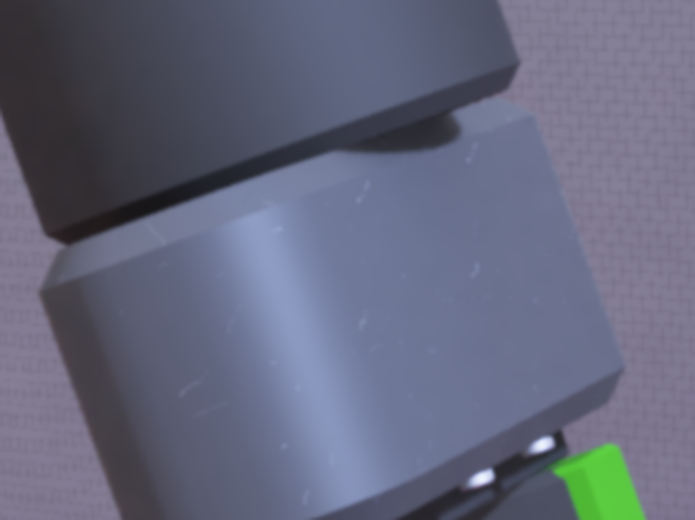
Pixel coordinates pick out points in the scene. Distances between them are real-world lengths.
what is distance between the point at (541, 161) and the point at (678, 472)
Estimated: 153.2 inches.
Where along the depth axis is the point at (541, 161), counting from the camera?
38.1 inches.
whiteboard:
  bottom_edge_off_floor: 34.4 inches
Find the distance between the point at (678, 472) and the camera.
That's 190.8 inches.
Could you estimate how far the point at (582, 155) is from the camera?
The depth is 192.4 inches.
